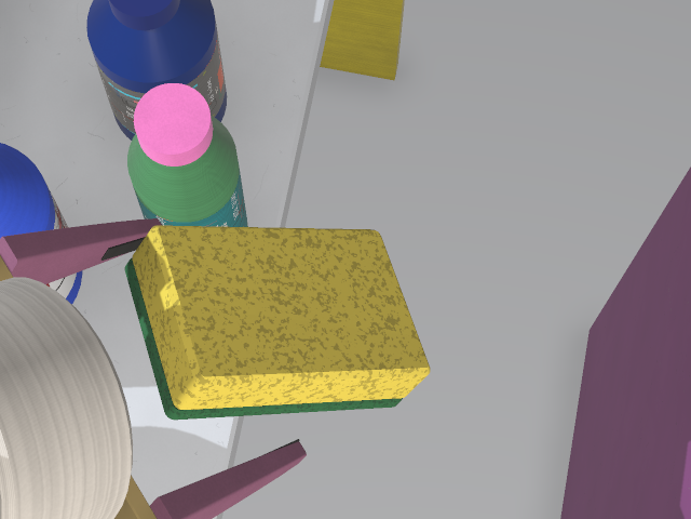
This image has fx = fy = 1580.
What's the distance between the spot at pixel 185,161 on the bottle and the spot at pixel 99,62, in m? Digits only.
0.096
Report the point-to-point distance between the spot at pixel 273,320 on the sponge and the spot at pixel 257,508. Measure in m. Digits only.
0.95
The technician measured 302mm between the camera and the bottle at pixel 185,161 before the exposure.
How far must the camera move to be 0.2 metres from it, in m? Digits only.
0.102
